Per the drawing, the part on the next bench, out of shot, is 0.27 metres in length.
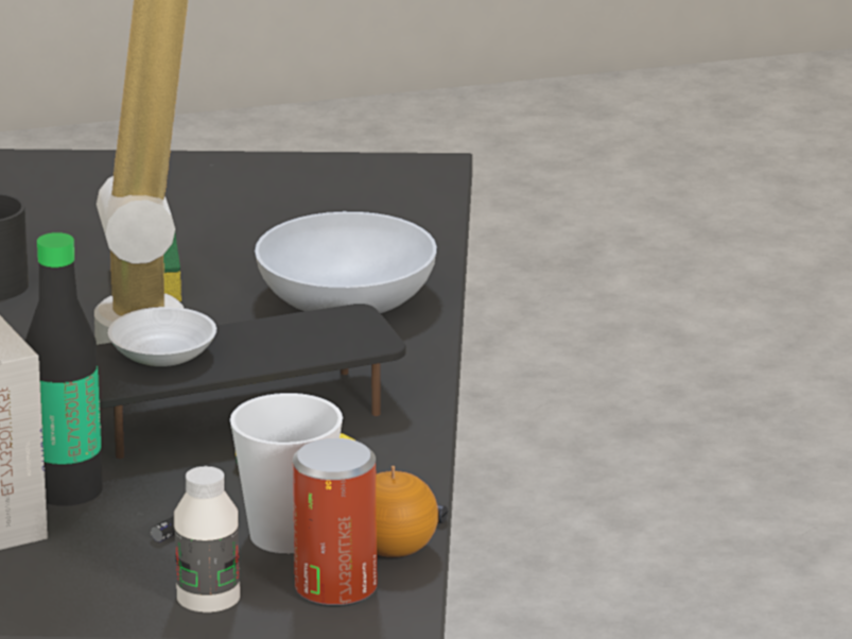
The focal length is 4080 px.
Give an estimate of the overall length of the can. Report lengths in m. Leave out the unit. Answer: 0.13
